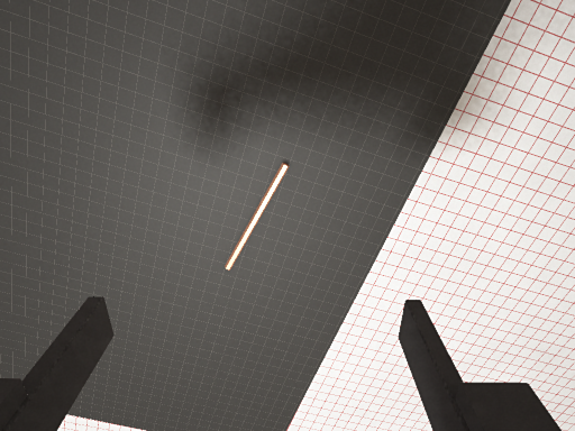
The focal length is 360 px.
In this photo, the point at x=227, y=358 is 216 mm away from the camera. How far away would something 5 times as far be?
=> 1080 mm
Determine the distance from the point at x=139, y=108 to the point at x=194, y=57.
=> 32 mm
